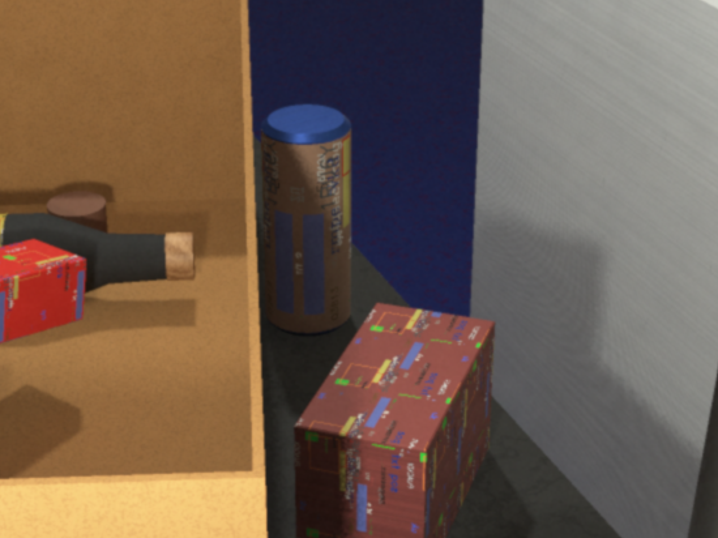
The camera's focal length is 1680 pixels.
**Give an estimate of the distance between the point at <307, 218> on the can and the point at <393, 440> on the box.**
0.24 metres.

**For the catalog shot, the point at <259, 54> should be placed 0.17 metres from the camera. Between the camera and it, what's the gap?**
3.22 metres.

